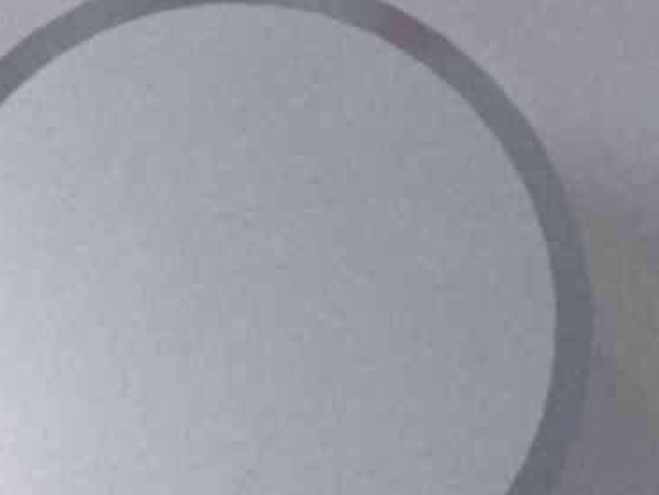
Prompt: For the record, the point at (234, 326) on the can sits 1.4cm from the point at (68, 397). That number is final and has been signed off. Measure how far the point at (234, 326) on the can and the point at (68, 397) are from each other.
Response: 1.4cm

